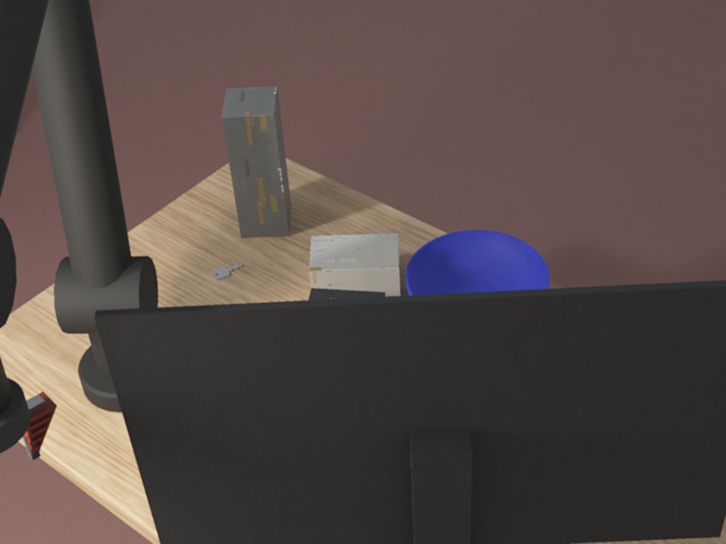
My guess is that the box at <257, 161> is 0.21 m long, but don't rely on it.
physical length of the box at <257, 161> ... 0.23 m.
